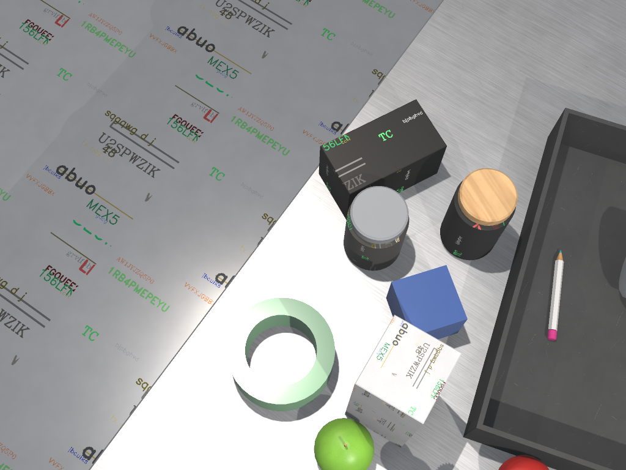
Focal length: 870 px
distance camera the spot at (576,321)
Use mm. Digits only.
979

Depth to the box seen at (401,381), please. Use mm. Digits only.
771

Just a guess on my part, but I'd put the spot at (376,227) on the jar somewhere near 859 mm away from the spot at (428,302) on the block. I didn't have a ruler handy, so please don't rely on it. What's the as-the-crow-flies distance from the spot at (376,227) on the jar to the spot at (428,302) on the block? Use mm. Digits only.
98

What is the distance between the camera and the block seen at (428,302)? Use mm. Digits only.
922

